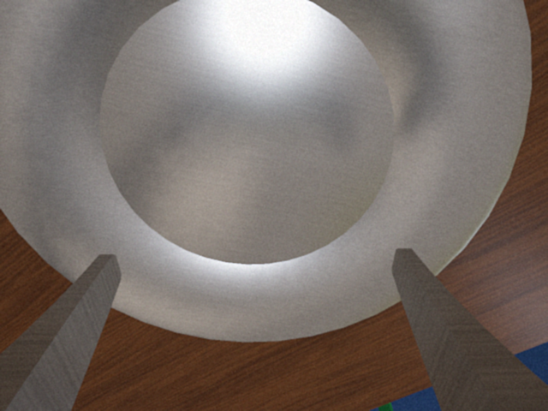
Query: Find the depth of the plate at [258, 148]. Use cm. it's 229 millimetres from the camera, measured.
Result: 22.9 cm.
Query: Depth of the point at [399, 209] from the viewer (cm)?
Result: Approx. 24.8 cm.
